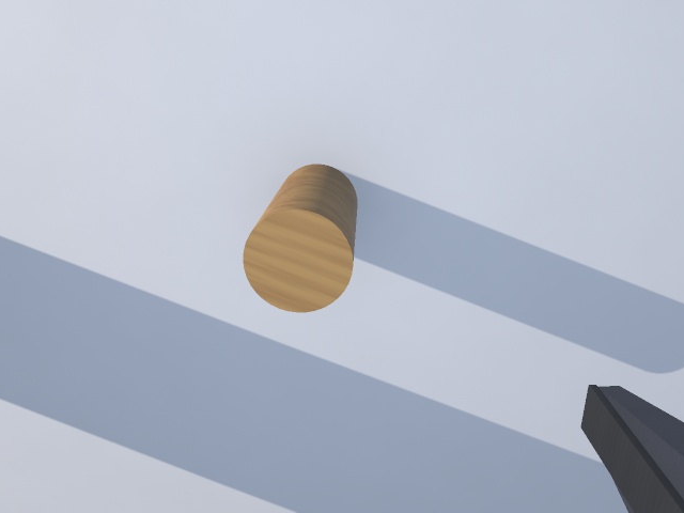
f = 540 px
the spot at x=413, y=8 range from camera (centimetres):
19.9
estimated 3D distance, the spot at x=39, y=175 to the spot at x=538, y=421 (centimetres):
25.2
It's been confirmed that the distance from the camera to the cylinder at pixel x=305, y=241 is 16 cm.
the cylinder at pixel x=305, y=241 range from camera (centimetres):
16
